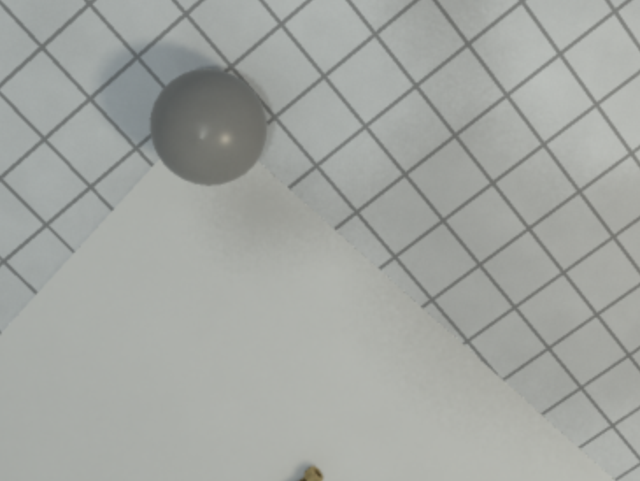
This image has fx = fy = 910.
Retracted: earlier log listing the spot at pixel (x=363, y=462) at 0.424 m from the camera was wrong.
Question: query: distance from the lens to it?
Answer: ~0.461 m

